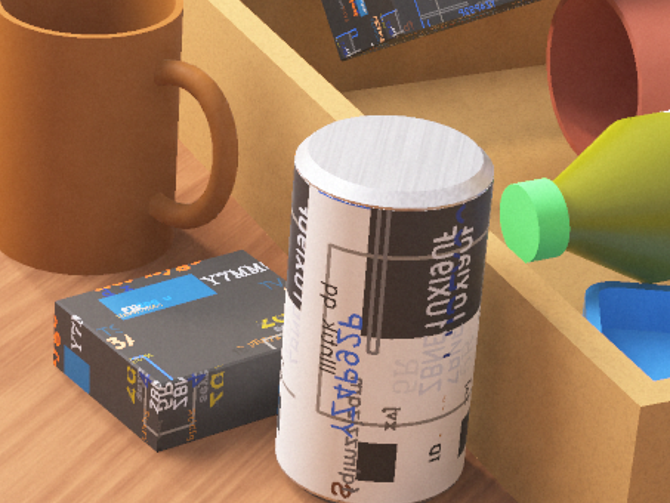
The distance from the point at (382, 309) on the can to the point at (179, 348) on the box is 10.4 centimetres.
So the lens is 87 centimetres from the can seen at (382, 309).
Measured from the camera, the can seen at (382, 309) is 87 centimetres away.
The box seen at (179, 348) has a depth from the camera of 94.4 centimetres.
